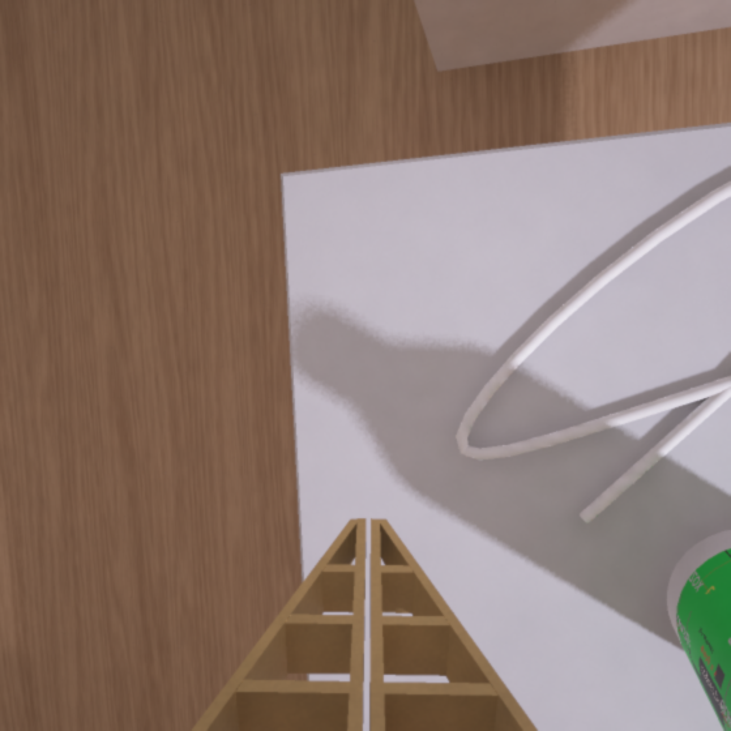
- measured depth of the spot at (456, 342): 25 cm.
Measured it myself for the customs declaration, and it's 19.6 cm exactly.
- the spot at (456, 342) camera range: 19.6 cm.
